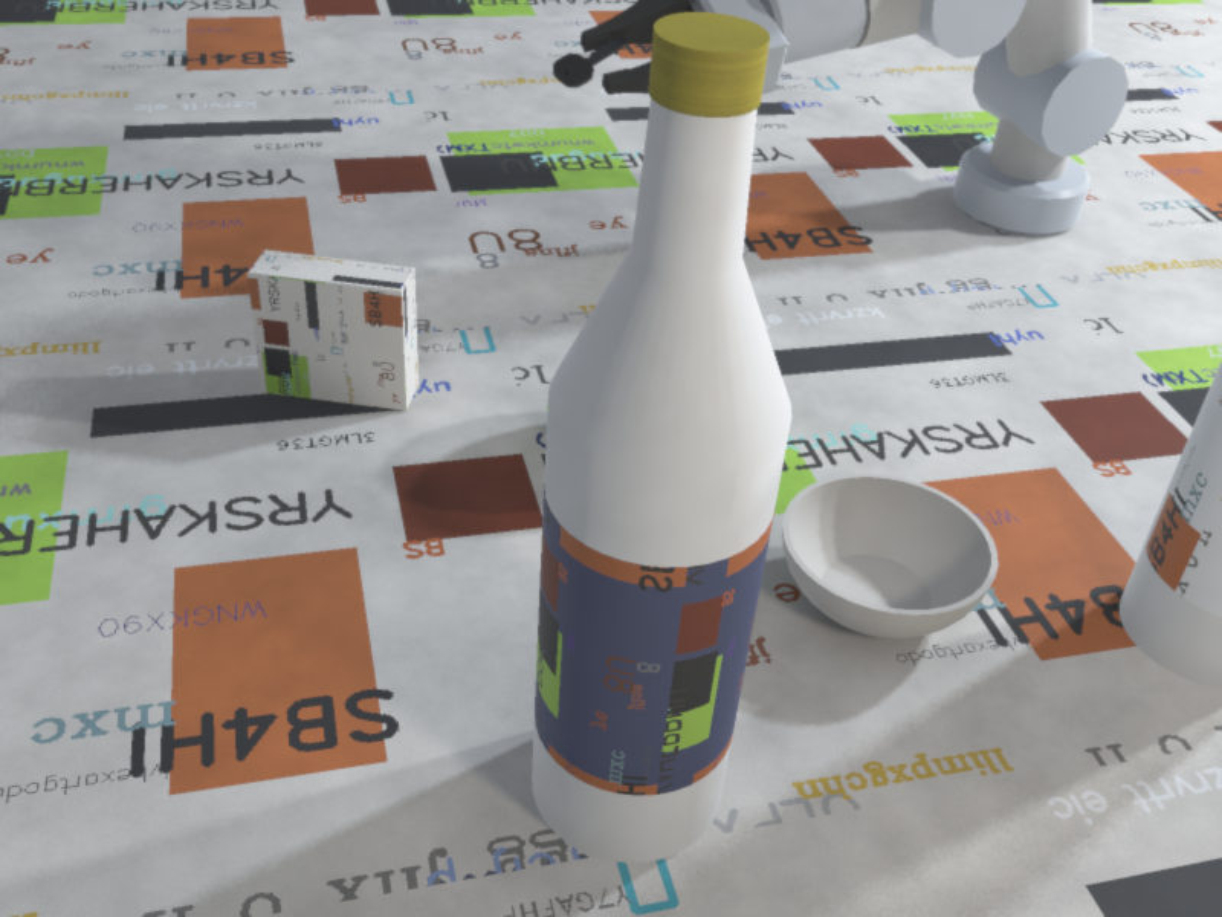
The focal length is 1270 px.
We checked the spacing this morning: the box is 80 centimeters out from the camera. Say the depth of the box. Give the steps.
Distance from the camera ~ 80.0 cm (your figure)
No estimate is needed, so the answer is 80.0 cm.
